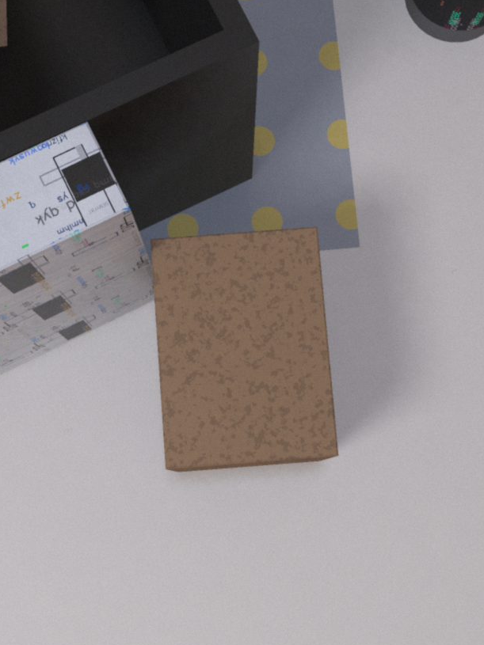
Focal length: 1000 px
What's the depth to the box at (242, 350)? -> About 43.2 centimetres
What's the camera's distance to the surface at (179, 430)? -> About 42.7 centimetres
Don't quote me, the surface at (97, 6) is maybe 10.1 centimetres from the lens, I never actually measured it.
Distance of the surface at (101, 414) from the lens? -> About 52.4 centimetres
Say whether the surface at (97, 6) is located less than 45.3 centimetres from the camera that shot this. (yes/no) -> No
